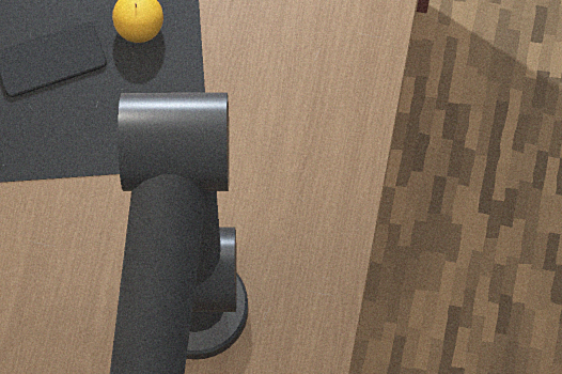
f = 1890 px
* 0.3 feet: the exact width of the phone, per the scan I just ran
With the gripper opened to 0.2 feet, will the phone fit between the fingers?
no
